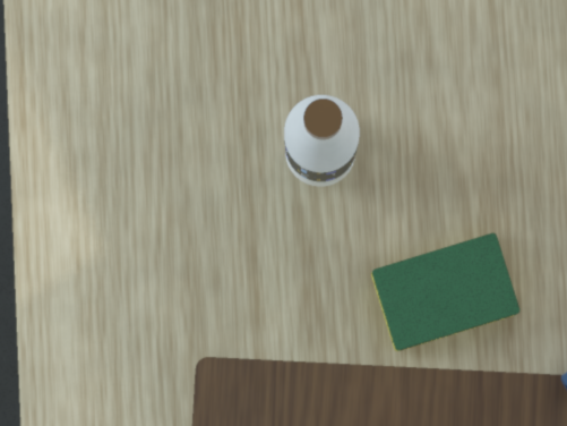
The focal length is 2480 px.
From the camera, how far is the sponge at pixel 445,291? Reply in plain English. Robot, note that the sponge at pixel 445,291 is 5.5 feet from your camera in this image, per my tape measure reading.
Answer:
Based on your figure, 5.5 feet.
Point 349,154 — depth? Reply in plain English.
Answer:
Depth: 5.2 feet.
